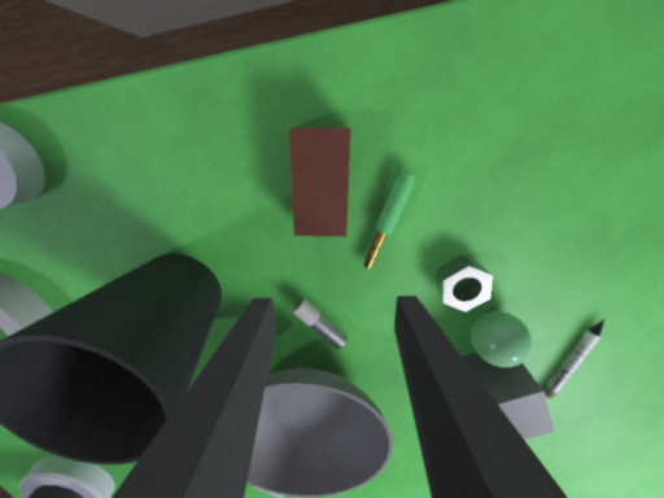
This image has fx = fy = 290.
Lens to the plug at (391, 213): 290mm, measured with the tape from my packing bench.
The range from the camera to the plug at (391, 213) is 290mm.
